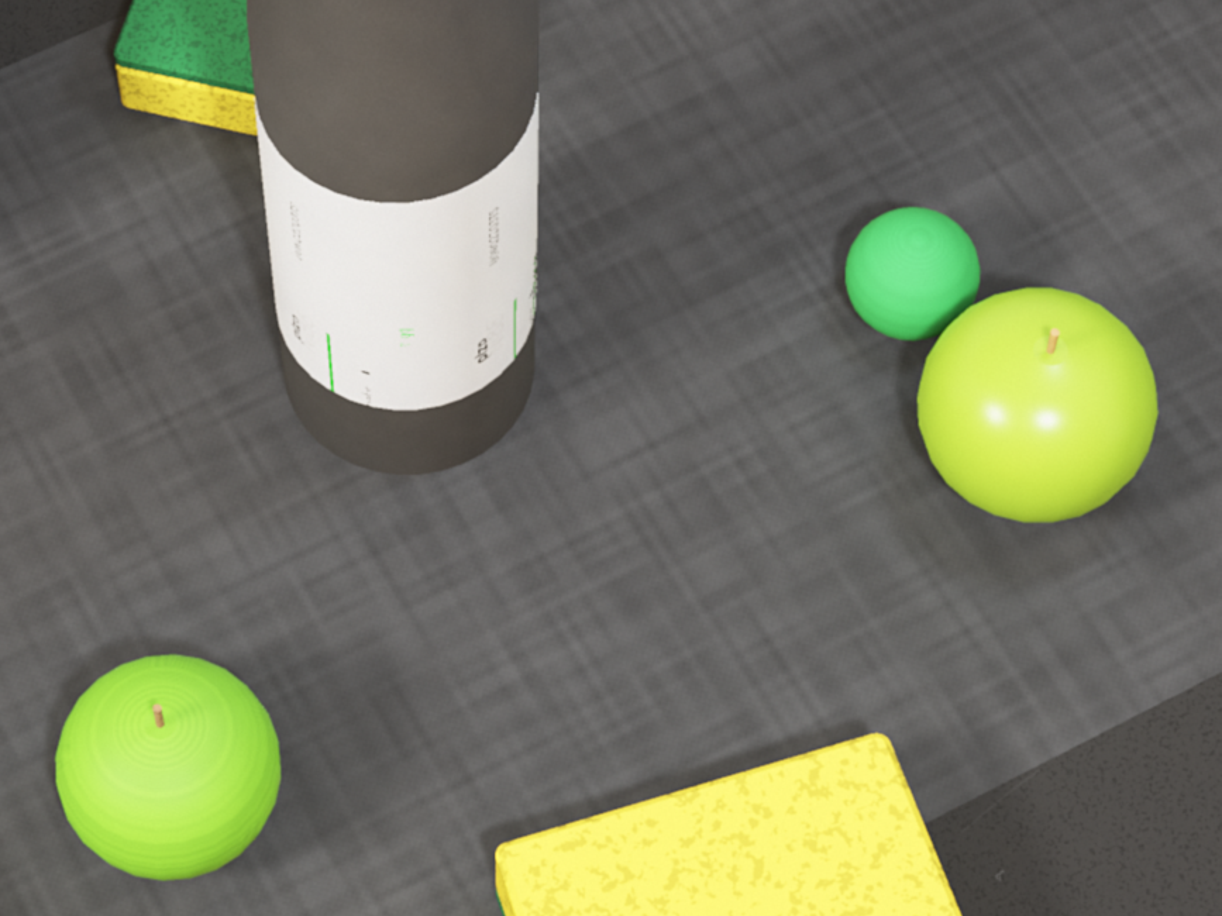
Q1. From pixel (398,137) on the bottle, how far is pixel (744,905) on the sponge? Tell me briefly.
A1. ~230 mm

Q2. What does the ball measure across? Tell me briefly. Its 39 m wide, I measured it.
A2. That 39 m doesn't fit this picture. I'd estimate 39 mm.

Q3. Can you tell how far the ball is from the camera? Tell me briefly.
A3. That's 1099 mm.

